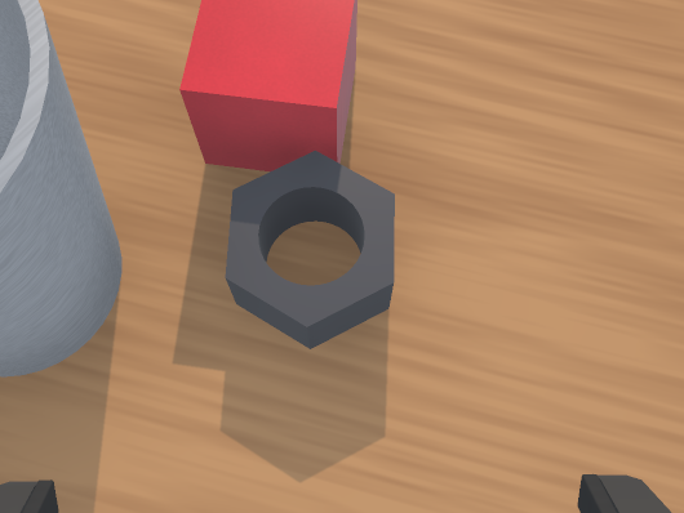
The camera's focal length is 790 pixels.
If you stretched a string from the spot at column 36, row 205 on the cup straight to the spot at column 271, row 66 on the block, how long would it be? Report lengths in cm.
7.2
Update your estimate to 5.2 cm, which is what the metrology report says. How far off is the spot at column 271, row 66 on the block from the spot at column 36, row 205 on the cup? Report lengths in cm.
5.2
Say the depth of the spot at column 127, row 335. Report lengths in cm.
14.1
